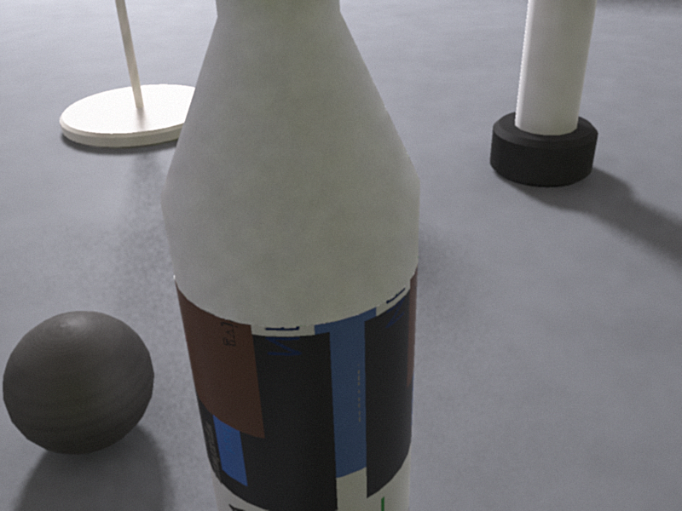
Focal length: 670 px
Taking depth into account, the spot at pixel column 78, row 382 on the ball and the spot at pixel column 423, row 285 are 0.194 m apart.
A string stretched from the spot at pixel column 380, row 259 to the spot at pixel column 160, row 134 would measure 0.457 m.
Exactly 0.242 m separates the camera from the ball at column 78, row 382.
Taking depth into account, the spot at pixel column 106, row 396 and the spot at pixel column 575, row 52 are 0.359 m apart.
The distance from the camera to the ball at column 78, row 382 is 0.242 m.
